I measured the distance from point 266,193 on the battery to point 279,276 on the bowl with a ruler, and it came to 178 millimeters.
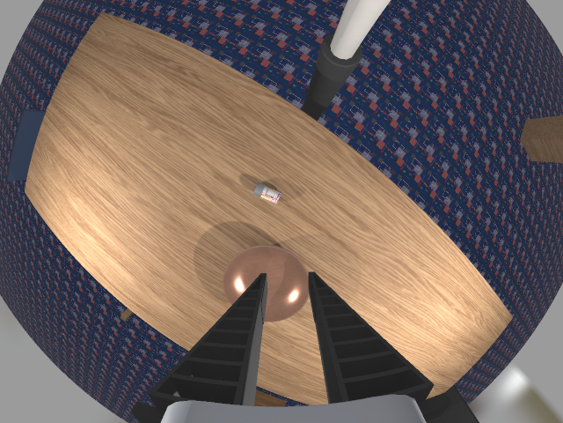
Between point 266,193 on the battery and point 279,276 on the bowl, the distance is 178 millimeters.
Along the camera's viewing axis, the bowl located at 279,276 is 475 millimeters out.
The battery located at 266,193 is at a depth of 423 millimeters.
